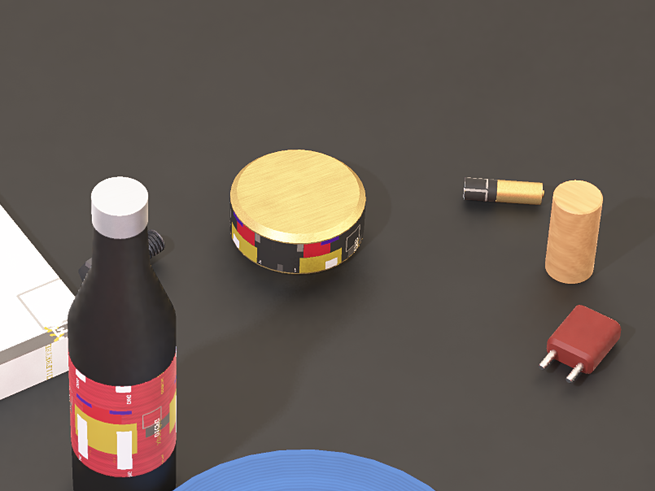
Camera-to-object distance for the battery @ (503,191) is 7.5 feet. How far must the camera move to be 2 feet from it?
5.5 feet
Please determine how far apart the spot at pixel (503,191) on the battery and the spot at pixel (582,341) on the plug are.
about 0.5 feet
